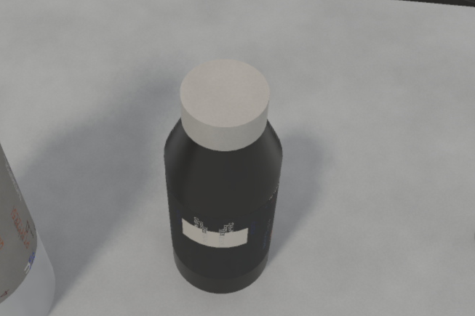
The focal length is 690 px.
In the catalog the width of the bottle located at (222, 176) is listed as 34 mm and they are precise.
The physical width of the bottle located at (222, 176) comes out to 34 mm.
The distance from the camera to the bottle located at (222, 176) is 190 mm.
